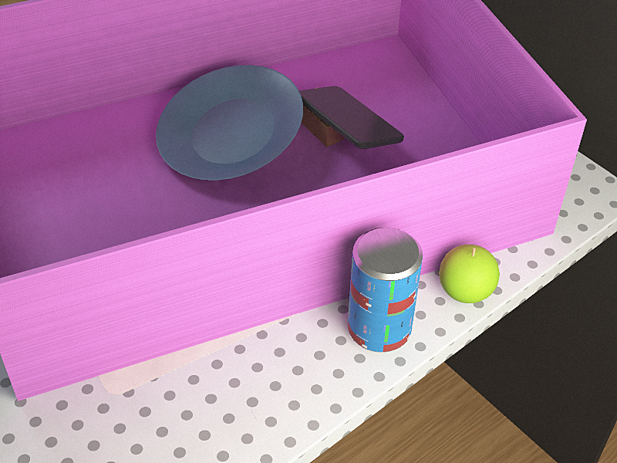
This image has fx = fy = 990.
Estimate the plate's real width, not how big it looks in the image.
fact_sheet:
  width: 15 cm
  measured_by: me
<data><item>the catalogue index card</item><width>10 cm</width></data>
15 cm wide.
